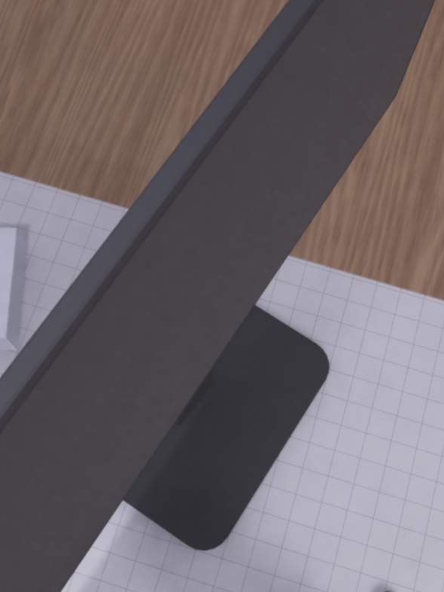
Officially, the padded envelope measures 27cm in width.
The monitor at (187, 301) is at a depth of 40.7cm.
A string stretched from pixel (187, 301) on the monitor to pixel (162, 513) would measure 37.8cm.
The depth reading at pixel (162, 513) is 73.1cm.
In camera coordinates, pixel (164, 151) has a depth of 155.6cm.
